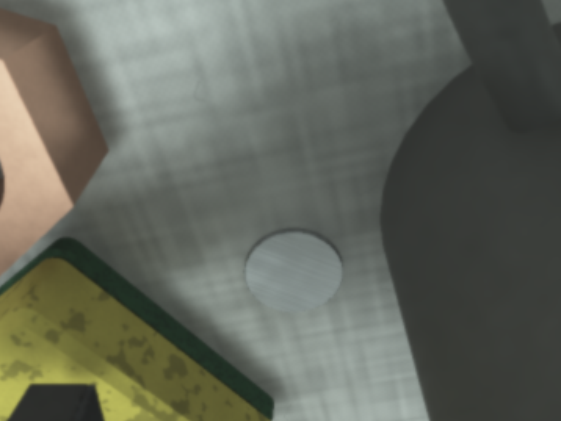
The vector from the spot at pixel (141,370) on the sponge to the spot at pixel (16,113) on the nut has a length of 51 millimeters.
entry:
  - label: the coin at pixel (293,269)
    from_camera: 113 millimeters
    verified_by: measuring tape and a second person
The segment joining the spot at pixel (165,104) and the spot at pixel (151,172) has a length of 14 millimeters.
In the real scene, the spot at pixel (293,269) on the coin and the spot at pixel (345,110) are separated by 34 millimeters, point to point.
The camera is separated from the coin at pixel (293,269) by 113 millimeters.
